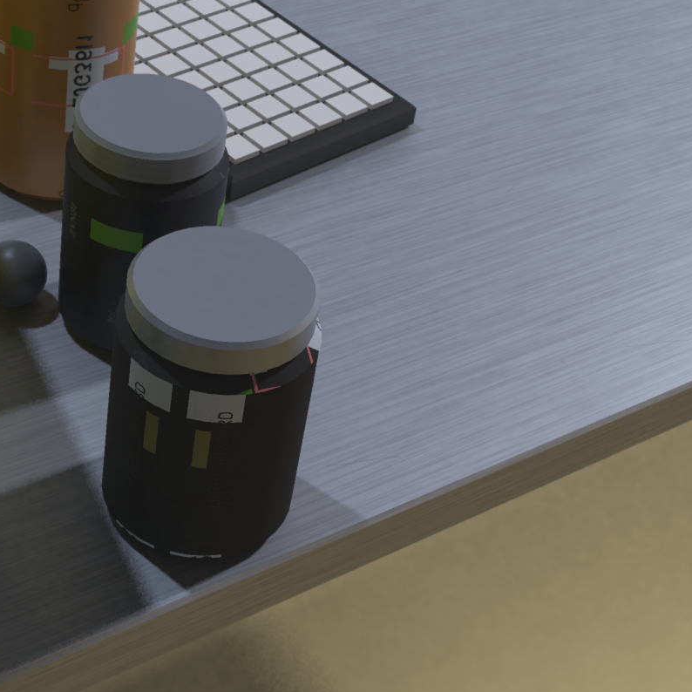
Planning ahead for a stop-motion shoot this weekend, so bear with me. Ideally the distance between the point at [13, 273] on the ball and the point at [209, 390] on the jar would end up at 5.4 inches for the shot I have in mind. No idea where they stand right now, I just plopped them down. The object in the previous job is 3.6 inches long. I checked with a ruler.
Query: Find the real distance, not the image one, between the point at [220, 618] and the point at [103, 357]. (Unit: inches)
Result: 5.3 inches.
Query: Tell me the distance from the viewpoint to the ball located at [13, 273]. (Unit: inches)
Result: 27.7 inches.
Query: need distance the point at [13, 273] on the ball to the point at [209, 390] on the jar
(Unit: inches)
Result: 6.8 inches.
